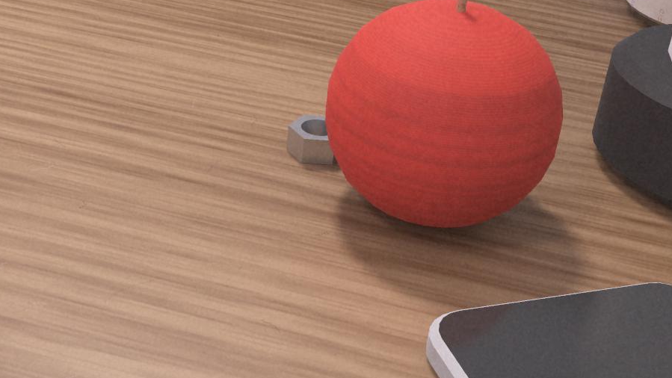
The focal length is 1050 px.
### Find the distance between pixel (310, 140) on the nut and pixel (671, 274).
0.109 m.

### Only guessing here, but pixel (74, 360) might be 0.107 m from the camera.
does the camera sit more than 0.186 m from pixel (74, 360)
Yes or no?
Yes.

